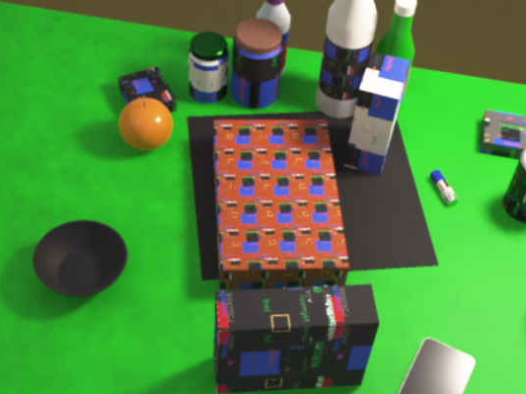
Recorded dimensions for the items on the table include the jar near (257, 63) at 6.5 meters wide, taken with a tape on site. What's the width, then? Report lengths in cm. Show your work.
6.5 meters can't be right, so I'll go by the picture.
Distance ≈ 145.5 cm
Endpoints: (232, 61), (281, 65)
Size in the image = √((281 − 232)² + (65 − 61)²) = 49 px
Focal length ≈ 900 px
Real size = distance × size in the image ÷ focal length = 145.5 × 49 ÷ 900 = 7.9 cm
